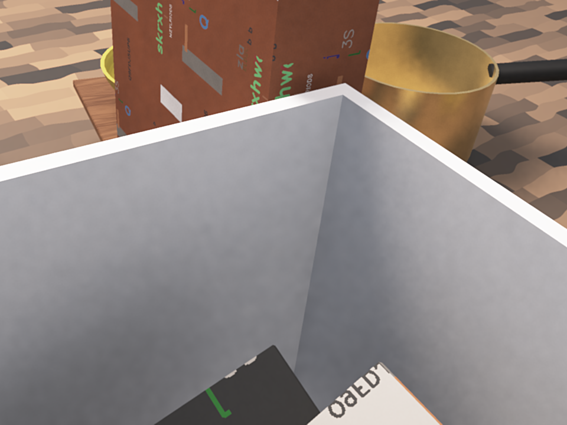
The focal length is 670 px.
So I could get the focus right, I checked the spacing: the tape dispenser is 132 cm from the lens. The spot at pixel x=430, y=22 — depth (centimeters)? 102.9
